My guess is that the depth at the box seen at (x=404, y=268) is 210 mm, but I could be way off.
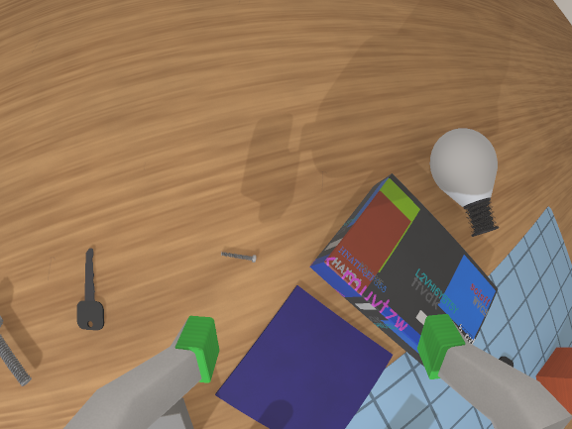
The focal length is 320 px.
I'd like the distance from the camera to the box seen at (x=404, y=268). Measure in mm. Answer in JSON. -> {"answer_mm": 198}
